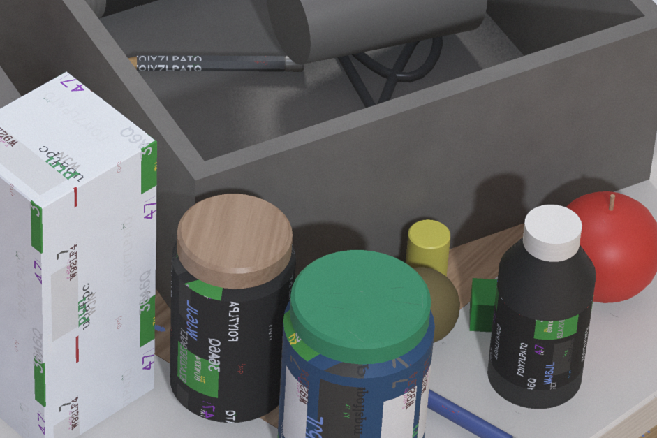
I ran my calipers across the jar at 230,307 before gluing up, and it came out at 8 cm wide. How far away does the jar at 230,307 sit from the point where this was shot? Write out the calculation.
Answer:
Real size ≈ 8.0 cm (given)
Edges: (171, 306), (285, 309)
Size in pixels = √((285 − 171)² + (309 − 306)²) = 114 px
Focal length ≈ 3330 px
Distance from the camera = focal length × real size / size in pixels = 3330 × 8.0 / 114 = 233.7 cm
